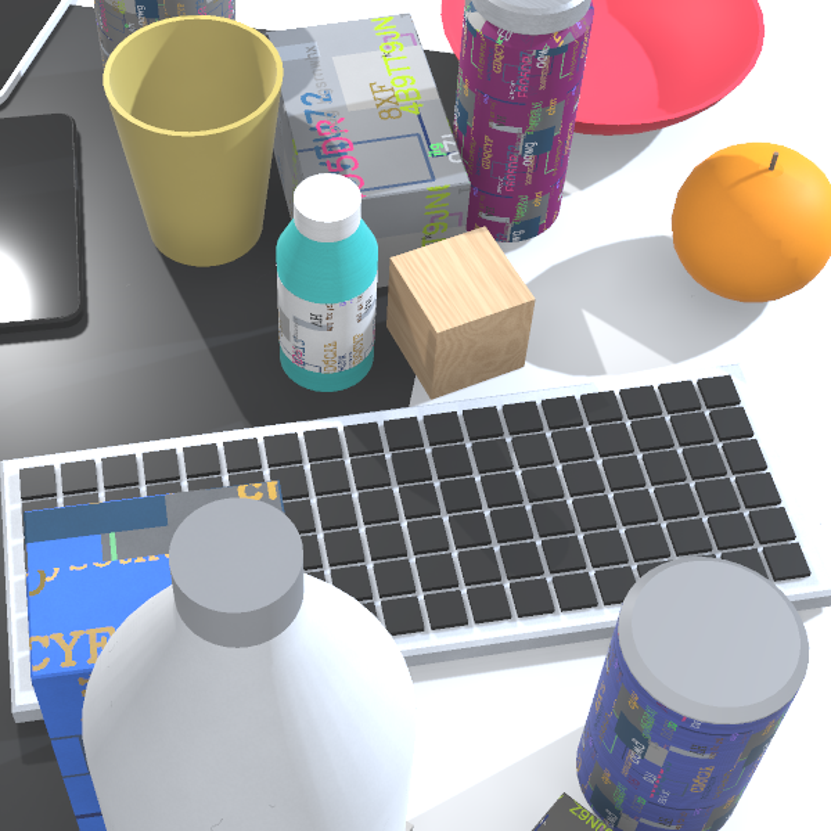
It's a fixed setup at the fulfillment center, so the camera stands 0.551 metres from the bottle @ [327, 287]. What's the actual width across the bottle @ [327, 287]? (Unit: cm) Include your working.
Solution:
Distance from the camera = 55.1 cm, as given
Edges: (277, 282), (376, 282)
Size in pixels = 376 − 277 = 99 px
Focal length ≈ 1560 px
Physical size = distance from the camera × size in pixels / focal length = 55.1 × 99 / 1560 = 3.5 cm
